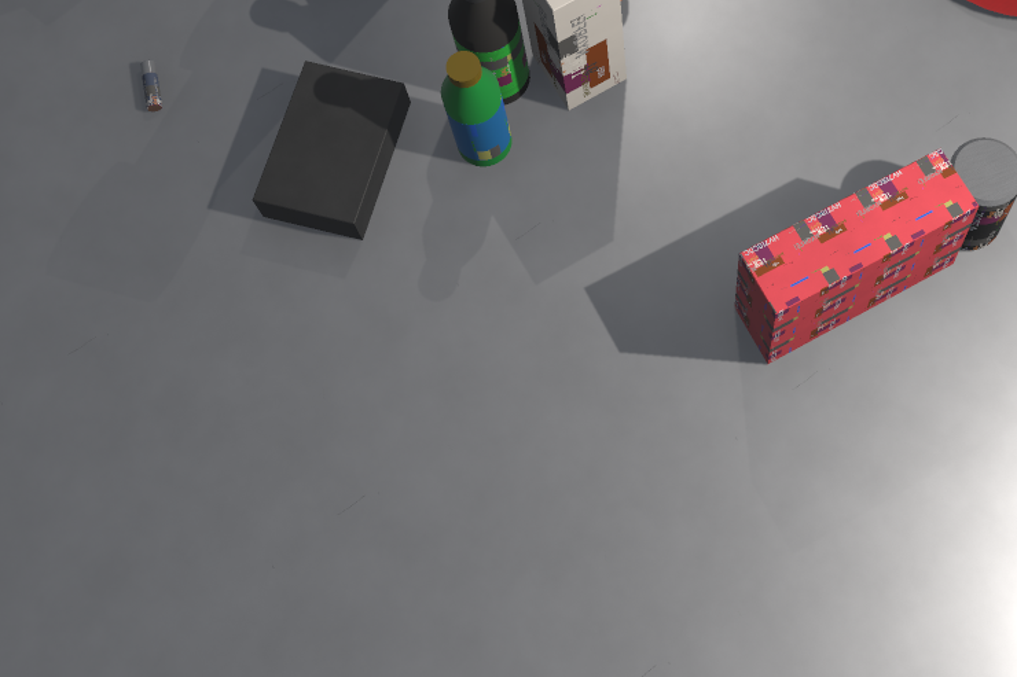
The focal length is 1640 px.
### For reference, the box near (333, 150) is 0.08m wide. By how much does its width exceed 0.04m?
0.04m

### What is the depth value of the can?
~1.08m

